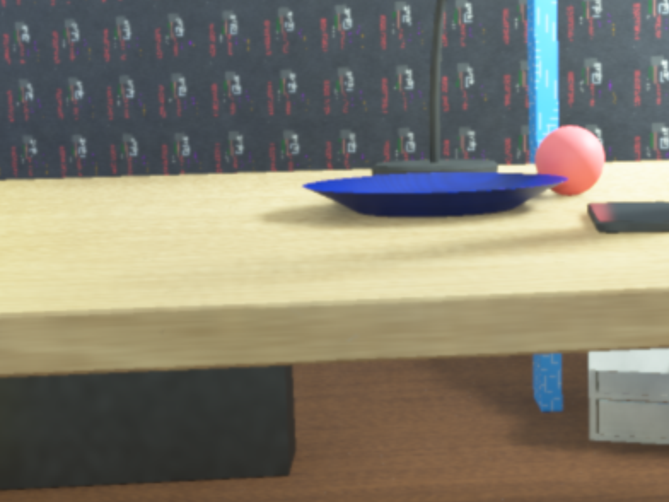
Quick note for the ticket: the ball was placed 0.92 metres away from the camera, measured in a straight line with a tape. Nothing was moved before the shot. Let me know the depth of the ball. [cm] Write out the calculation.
Distance = 92.0 cm (as stated)
So the depth is 92.0 cm.
